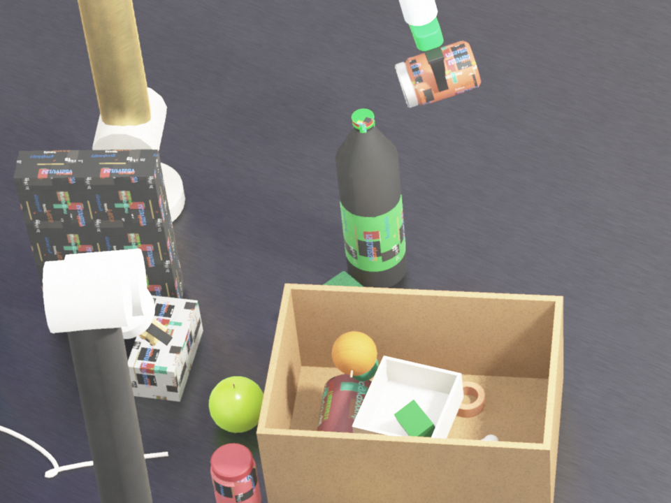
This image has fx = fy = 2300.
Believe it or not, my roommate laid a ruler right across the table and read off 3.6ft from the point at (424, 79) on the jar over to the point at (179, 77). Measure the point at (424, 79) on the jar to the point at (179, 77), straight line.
Straight line: 3.6ft.

